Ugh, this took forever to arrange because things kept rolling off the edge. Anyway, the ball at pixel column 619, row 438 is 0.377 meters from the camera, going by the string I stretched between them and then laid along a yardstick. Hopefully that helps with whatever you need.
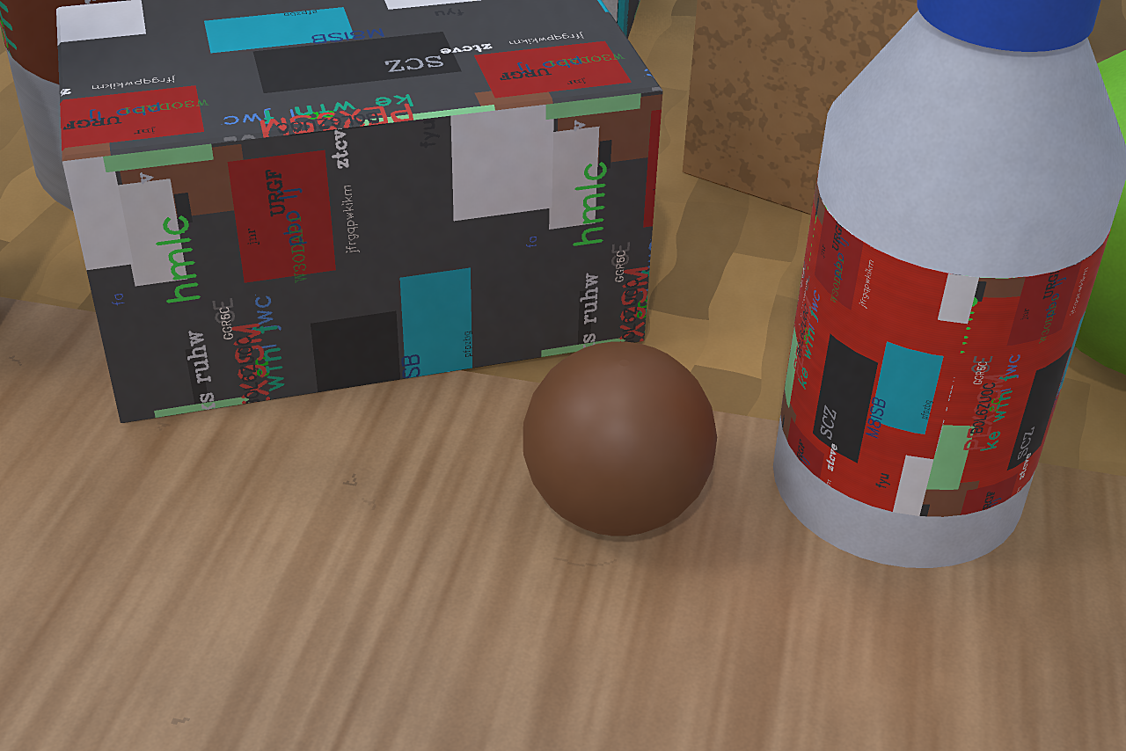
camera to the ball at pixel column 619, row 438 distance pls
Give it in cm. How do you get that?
Depth = 37.7 cm (your figure)
No estimate is needed, so the answer is 37.7 cm.
